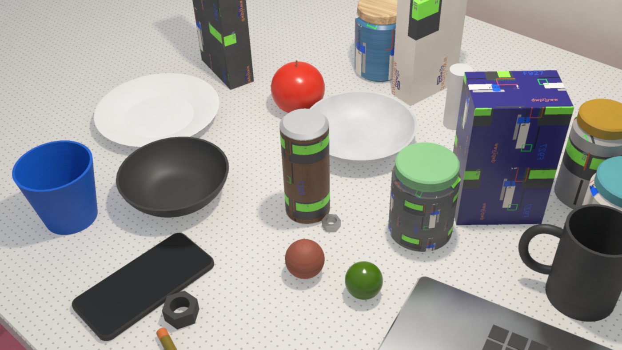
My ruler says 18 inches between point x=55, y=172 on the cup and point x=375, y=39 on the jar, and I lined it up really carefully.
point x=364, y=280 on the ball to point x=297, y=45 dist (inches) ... 20.3
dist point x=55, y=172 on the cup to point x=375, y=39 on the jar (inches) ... 18
